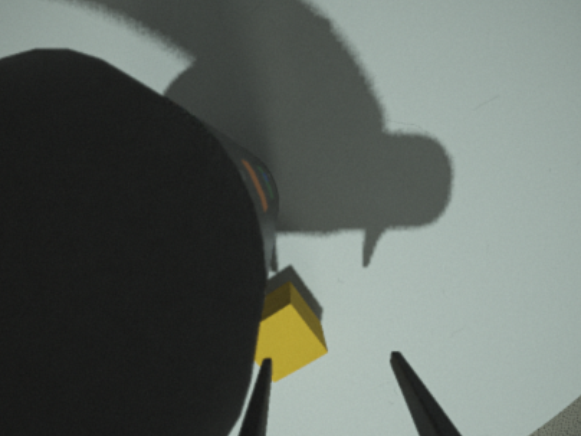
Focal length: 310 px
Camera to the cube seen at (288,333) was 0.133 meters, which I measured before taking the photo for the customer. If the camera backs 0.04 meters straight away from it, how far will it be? 0.173 meters
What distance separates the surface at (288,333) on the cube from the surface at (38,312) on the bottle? about 0.131 meters
